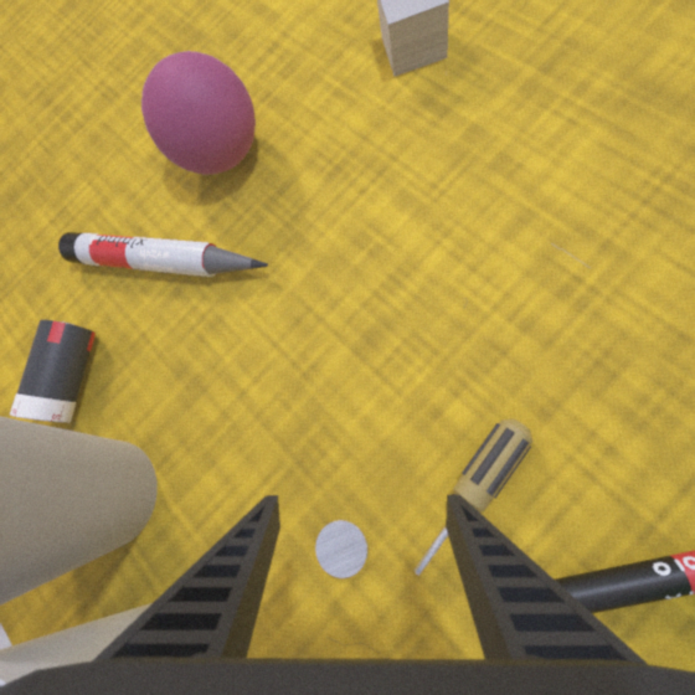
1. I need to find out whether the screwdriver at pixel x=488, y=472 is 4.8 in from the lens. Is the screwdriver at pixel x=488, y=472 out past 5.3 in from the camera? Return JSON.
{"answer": true}
